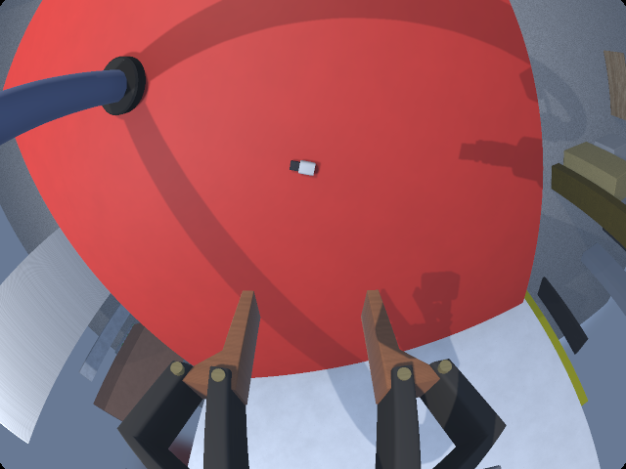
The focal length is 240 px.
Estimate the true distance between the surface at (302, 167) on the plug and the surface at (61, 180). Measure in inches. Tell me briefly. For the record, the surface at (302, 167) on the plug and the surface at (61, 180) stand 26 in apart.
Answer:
I get 26 in.
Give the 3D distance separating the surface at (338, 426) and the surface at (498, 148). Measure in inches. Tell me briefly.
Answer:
31.3 in
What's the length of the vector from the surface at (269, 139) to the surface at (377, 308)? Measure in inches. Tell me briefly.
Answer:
It comes to 12.6 in.
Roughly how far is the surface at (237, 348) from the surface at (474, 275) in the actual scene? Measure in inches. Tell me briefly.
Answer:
23 in
